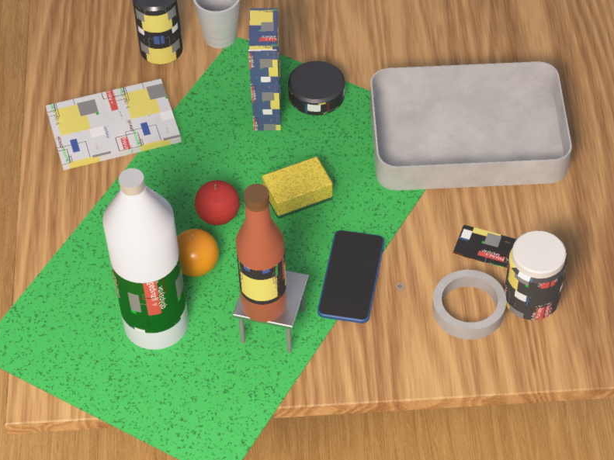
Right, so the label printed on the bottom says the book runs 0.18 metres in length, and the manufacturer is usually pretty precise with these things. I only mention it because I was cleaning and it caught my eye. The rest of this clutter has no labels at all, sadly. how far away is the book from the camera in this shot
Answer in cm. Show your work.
Actual size: about 18.0 cm, as given
Edges: (54, 137), (171, 109)
Size in the image = sqrt((171 - 54)^2 + (137 - 109)^2) = 120 px
Focal length: about 1580 px
Depth = focal length * actual size / size in the image = 1580 * 18.0 / 120 = 237.0 cm
